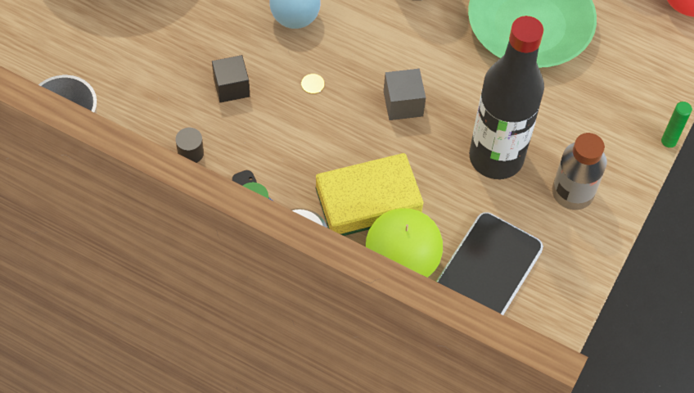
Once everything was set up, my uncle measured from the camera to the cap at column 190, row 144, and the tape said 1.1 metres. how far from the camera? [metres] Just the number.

1.1

